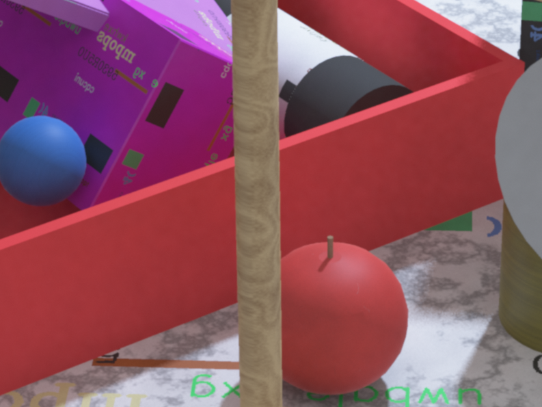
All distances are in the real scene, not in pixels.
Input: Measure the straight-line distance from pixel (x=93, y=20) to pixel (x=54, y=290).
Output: About 15.6 cm
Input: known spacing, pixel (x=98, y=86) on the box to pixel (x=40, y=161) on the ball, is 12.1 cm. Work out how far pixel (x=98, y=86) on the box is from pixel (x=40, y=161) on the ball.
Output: 12.1 cm
